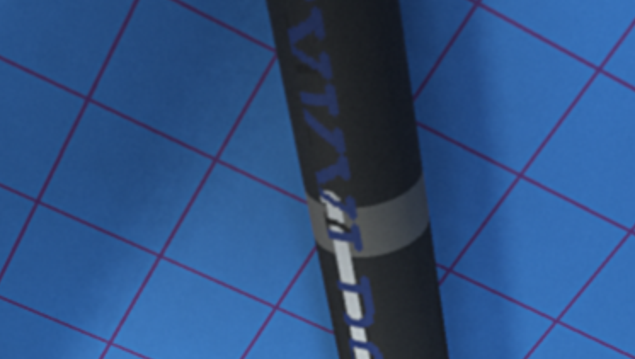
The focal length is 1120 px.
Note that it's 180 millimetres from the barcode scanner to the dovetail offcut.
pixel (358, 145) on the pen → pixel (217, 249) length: 22 millimetres
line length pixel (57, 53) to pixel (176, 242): 19 millimetres
